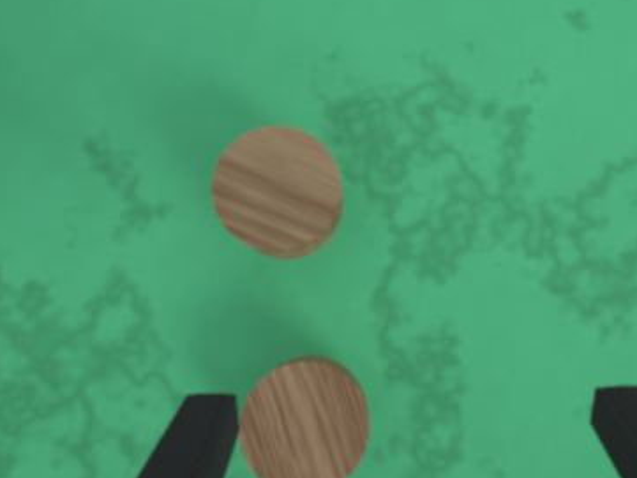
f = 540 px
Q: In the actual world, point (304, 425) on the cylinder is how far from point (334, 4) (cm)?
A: ~14.9 cm
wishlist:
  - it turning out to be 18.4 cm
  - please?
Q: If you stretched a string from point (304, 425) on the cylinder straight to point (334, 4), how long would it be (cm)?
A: About 14.9 cm.
